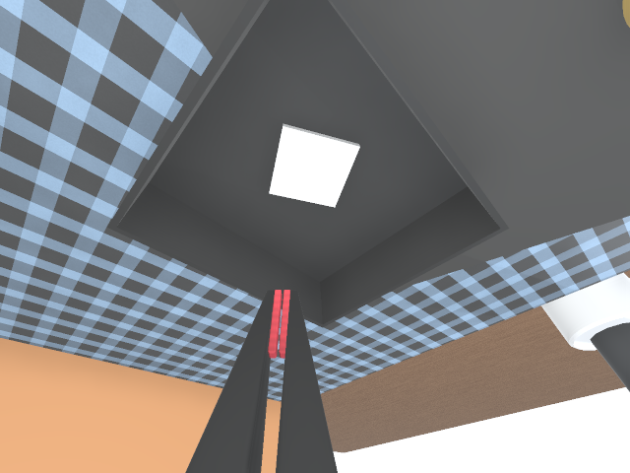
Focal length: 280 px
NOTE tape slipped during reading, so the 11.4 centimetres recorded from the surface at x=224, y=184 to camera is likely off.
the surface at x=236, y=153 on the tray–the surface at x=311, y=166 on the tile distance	4.5 centimetres
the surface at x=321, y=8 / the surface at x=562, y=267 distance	29.2 centimetres
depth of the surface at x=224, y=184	17.7 centimetres
